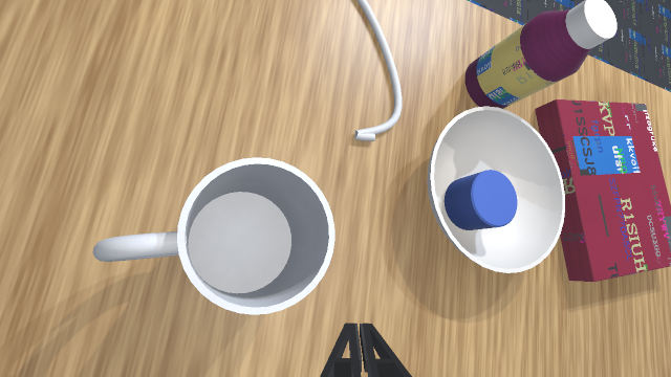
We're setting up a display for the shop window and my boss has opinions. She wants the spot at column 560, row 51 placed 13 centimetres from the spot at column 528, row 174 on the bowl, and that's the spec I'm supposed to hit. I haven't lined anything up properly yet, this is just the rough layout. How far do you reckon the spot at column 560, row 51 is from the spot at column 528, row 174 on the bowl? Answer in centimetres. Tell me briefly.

It comes to 10.1 centimetres.

